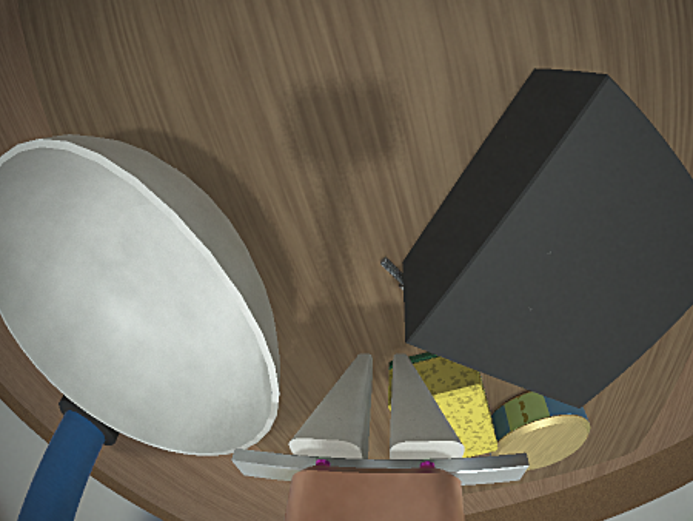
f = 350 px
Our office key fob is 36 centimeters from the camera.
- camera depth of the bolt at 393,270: 18 centimeters.
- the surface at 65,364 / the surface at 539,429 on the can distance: 34 centimeters.
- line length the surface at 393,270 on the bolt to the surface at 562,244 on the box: 9 centimeters.
